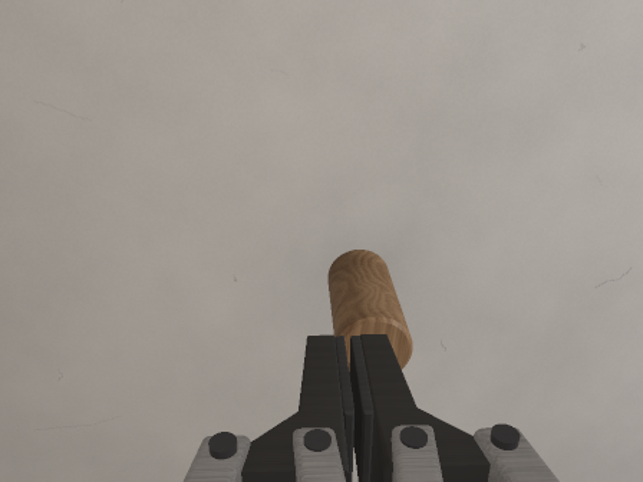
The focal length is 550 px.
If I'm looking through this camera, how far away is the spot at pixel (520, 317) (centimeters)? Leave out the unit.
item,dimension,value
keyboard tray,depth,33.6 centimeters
20.5
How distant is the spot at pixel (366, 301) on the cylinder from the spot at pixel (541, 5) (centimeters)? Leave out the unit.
10.1
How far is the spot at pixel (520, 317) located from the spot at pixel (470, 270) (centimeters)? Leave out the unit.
2.9
